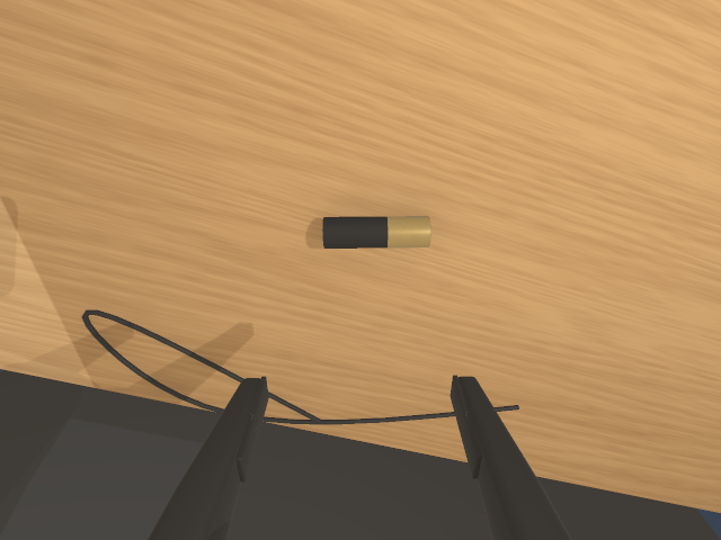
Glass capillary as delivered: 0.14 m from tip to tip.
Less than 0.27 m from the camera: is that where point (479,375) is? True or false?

False.

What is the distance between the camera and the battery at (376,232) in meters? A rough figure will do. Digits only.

0.26

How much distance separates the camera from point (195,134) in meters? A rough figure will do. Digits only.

0.25

